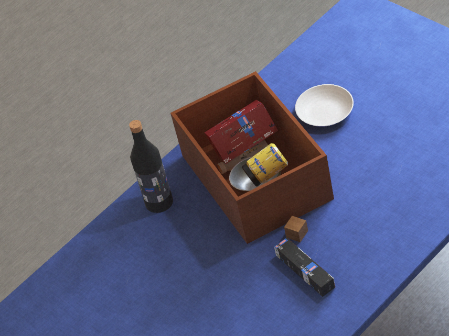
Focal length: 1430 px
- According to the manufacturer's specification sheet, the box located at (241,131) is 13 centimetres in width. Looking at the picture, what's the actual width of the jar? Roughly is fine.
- 9 centimetres wide.
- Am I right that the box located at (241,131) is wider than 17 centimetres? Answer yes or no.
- no
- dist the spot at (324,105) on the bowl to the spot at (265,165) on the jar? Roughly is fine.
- I get 53 centimetres.
